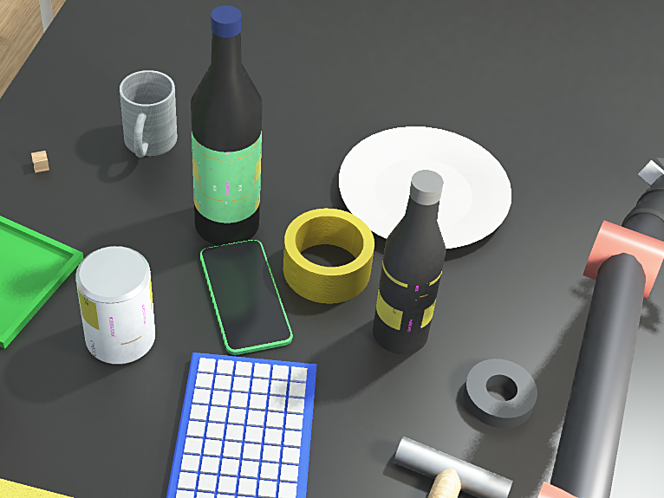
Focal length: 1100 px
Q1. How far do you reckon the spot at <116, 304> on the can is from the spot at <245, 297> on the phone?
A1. approx. 18 cm

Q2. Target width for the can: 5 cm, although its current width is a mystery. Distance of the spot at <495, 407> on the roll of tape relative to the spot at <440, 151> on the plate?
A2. approx. 38.3 cm

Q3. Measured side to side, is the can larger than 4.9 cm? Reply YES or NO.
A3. YES

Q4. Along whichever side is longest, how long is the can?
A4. approx. 12.5 cm

